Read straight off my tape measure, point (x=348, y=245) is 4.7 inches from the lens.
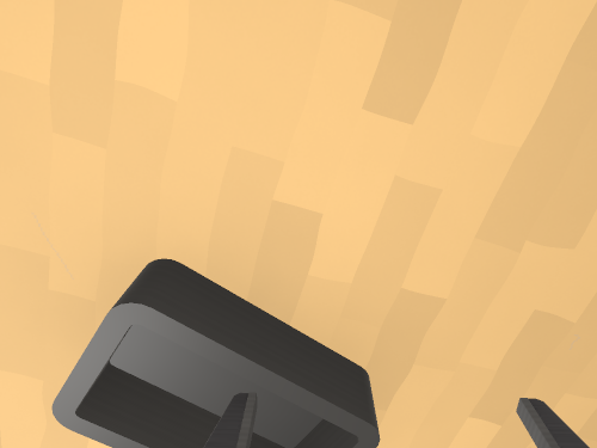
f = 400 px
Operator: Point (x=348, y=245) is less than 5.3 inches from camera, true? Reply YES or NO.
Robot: YES
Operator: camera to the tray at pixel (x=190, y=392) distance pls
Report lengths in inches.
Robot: 5.5
